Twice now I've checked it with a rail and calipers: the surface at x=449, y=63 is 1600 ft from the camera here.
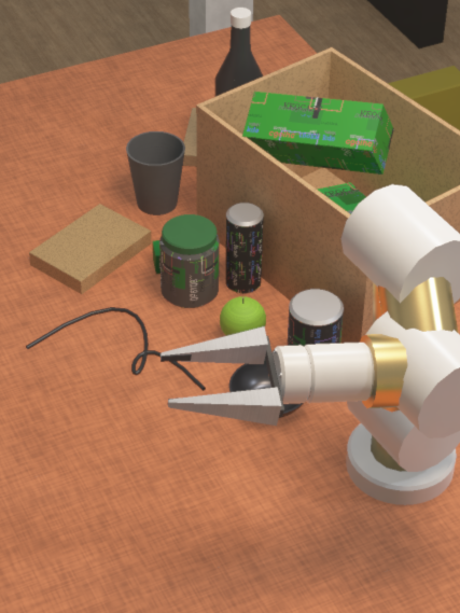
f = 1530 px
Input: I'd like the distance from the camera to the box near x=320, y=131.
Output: 7.1 ft
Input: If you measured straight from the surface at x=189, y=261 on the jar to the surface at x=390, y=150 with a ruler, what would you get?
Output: 1.3 ft
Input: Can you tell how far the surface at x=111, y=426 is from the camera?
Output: 6.8 ft
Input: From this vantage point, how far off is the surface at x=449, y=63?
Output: 1600 ft can't be right. It looks like about 14.8 ft.
